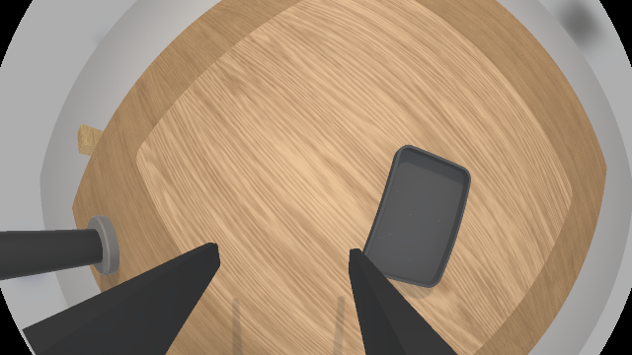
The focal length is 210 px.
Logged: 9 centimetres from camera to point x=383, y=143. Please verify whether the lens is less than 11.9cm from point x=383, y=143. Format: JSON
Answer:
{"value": true}
